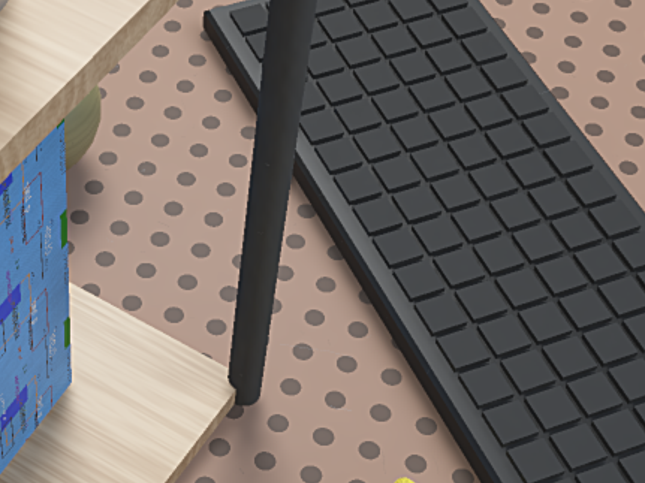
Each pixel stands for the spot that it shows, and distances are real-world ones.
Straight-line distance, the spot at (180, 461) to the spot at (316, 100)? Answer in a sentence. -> Measured in 3D, the distance from the spot at (180, 461) to the spot at (316, 100) is 0.201 m.
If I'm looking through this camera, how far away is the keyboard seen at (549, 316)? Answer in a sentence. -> Measured from the camera, the keyboard seen at (549, 316) is 0.648 m away.
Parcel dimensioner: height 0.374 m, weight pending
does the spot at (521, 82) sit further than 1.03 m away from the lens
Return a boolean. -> False
